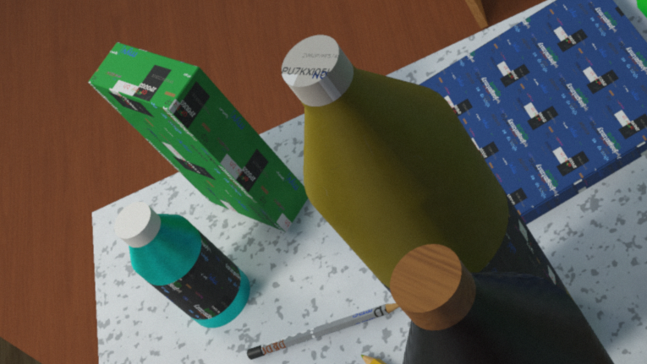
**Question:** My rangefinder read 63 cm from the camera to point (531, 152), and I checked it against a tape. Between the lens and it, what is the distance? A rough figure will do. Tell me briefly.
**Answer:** That's 63 cm.

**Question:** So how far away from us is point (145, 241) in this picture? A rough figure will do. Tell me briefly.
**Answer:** 62 cm from the camera.

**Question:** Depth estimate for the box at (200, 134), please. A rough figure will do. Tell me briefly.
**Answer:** 62 cm.

